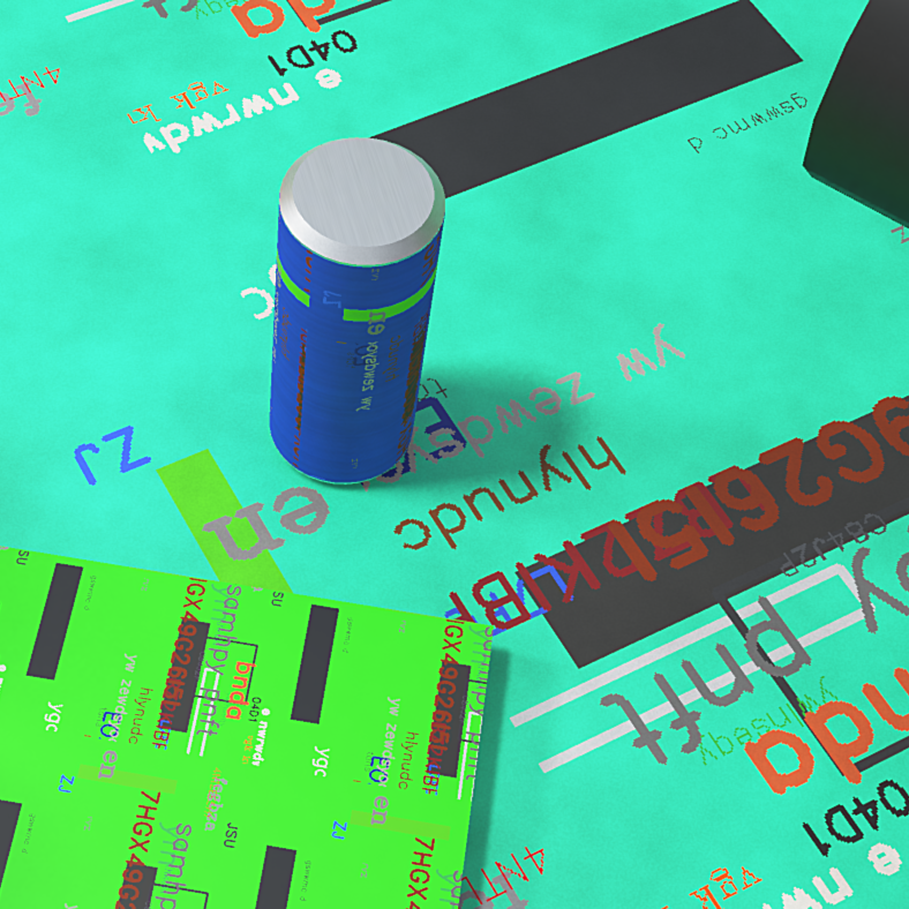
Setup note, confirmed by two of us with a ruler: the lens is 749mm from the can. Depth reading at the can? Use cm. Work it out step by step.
Distance ≈ 74.9 cm, as given
Answer: 74.9 cm
